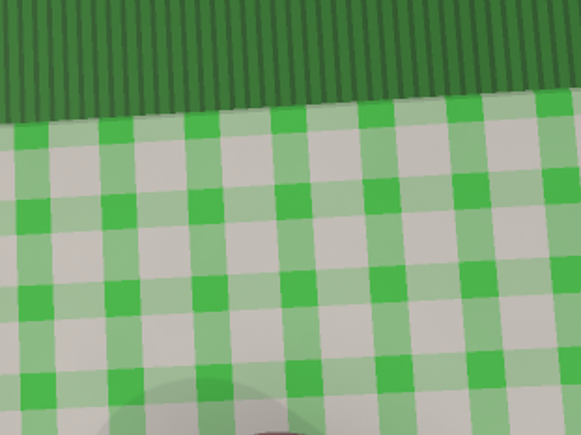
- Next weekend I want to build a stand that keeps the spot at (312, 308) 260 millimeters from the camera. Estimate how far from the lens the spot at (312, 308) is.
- 258 millimeters.
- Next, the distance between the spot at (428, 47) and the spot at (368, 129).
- Around 834 millimeters, point to point.
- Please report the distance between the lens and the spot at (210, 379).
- I'd estimate 253 millimeters.
